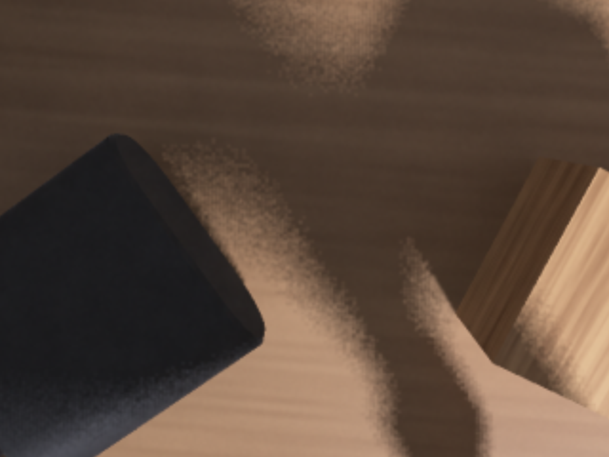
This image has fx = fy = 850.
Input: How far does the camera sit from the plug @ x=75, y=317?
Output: 12.2 cm from the camera.
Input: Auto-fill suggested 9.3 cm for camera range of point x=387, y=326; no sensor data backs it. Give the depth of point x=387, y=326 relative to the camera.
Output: Point x=387, y=326 sits about 14.8 cm away.
